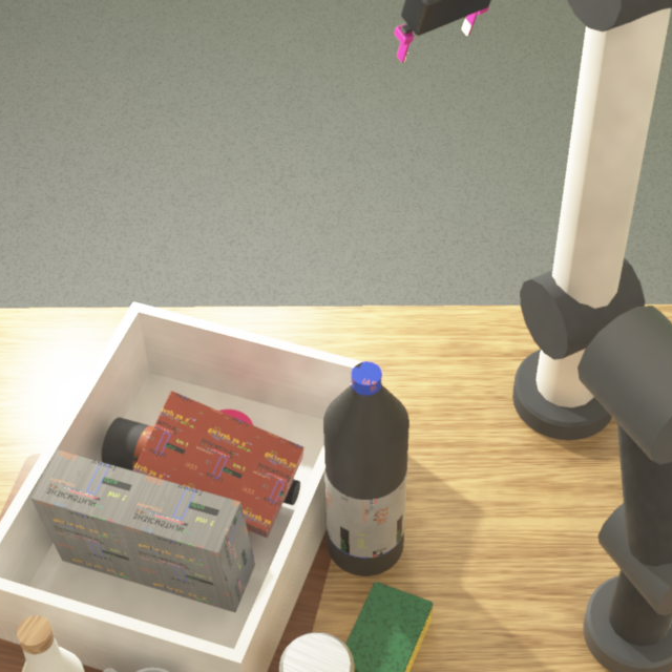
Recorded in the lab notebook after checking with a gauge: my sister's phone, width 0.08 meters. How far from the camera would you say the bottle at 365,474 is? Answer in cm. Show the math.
Physical size ≈ 8.5 cm
Opposite edges: (324, 468), (406, 468)
Size in the image = 406 - 324 = 82 px
Focal length ≈ 1350 px
Depth = focal length × physical size / size in the image = 1350 × 8.5 / 82 = 139.9 cm
